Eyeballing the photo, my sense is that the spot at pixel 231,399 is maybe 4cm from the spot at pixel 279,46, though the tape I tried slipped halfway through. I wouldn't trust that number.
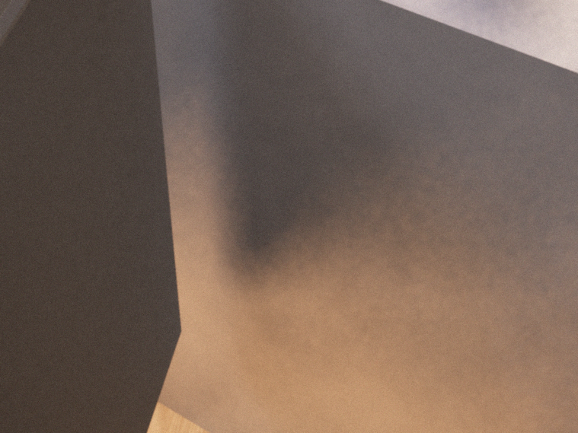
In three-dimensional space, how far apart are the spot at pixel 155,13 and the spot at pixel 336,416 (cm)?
Close to 32.2cm.
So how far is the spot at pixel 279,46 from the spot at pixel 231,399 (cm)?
Looks like 35.4cm.
